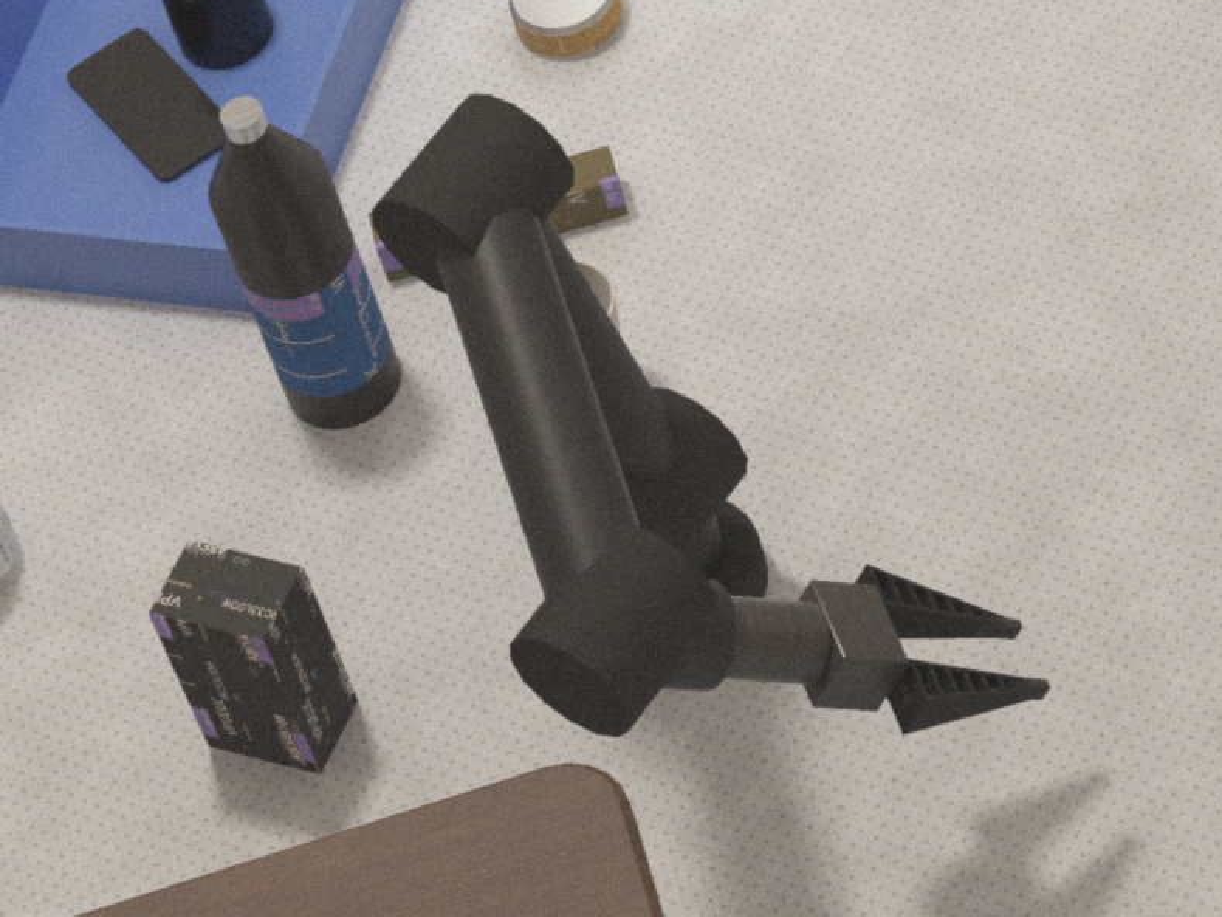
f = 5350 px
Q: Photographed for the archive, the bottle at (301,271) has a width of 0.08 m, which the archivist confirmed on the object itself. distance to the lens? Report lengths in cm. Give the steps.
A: Real span = 8.0 cm, as given
Endpoints: (242, 283), (354, 238)
Span in the image = sqrt((354 - 242)**2 + (283 - 238)**2) = 121 px
Distance from the camera = focal length * real span / span in the image = 5350 * 8.0 / 121 = 353.7 cm
